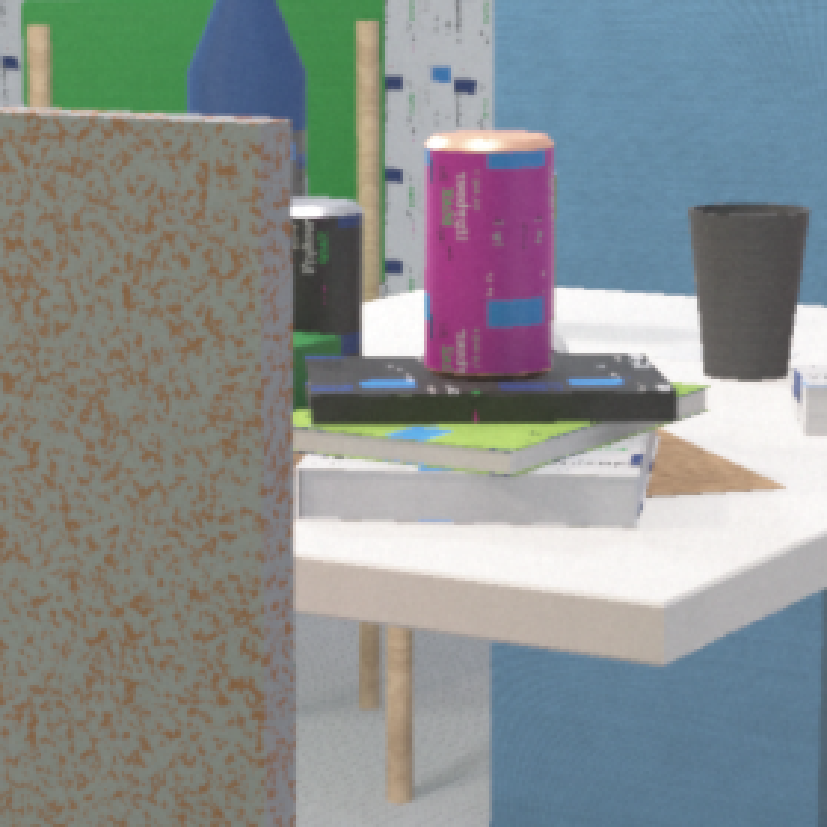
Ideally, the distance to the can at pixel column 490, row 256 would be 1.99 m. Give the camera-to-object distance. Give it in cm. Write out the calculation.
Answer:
Real size ≈ 12.5 cm
Edges: (489, 131), (489, 380)
Apparent size = 380 - 131 = 249 px
Focal length ≈ 3120 px
Depth = focal length * real size / apparent size = 3120 * 12.5 / 249 = 156.6 cm
